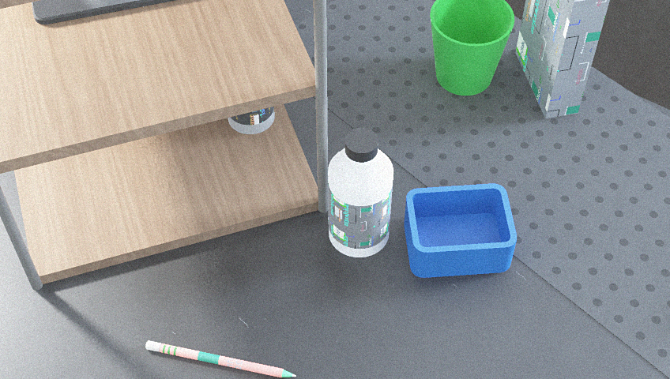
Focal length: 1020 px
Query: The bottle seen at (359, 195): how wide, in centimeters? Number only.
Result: 5.9
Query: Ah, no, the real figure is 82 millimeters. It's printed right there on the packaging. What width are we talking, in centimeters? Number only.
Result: 8.2
